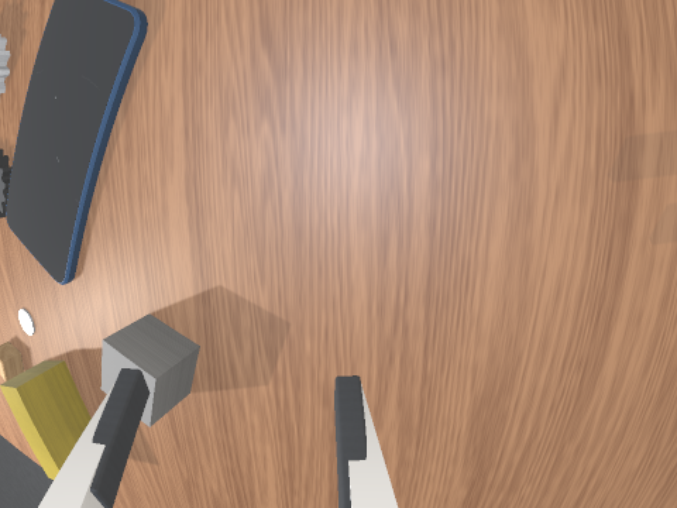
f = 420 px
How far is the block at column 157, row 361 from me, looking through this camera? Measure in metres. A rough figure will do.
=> 0.17 meters
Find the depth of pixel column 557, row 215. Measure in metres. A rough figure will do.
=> 0.13 meters
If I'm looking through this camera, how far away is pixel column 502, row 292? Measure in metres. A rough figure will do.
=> 0.14 meters
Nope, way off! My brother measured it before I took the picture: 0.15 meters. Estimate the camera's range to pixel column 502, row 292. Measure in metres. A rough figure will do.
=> 0.15 meters
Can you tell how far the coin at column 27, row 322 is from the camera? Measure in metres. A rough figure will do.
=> 0.26 meters
